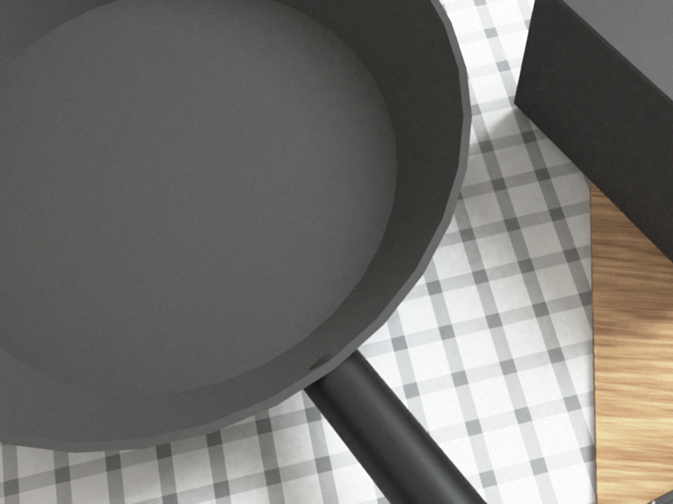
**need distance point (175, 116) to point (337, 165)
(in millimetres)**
73

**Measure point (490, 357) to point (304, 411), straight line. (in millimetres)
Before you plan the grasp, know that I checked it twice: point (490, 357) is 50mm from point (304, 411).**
50

